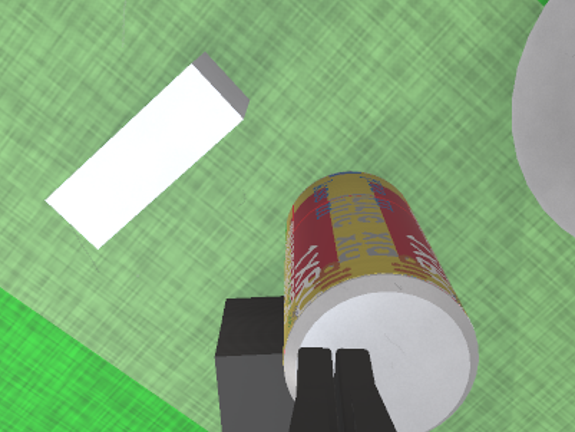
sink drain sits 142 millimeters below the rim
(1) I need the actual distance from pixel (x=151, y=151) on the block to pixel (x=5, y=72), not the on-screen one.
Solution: 93 millimeters
